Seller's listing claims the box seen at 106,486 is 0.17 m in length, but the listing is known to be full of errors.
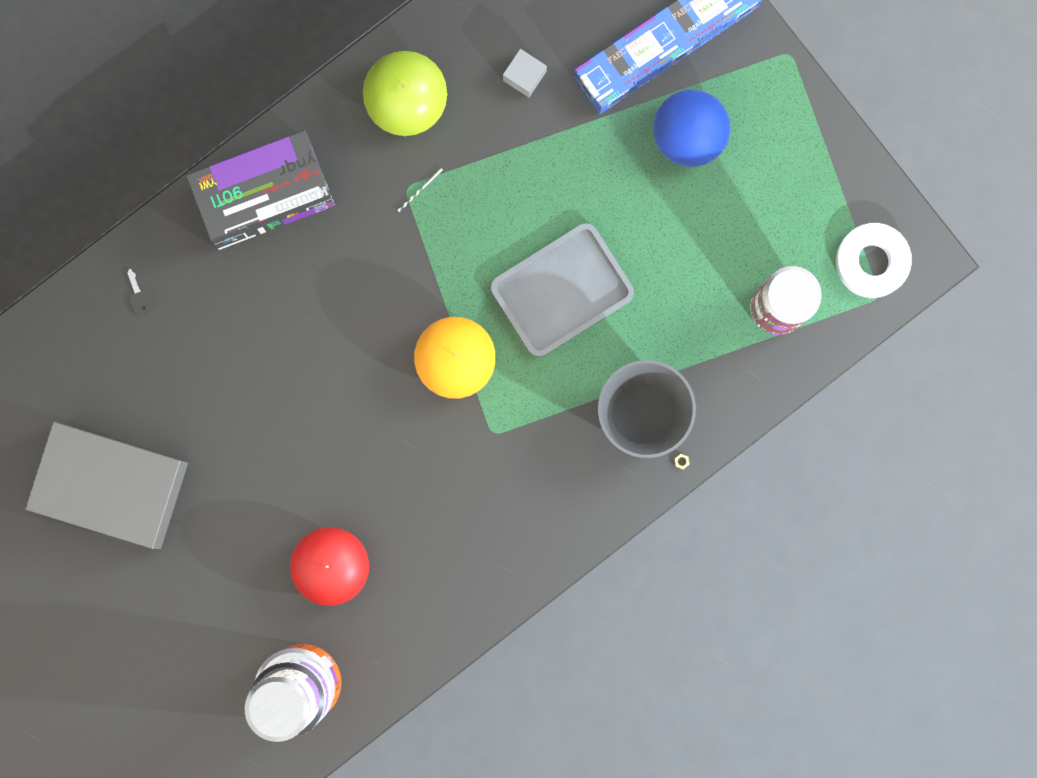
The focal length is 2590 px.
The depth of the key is 2.51 m.
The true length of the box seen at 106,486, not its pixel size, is 0.13 m.
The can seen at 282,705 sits 2.12 m from the camera.
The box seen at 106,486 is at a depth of 2.44 m.
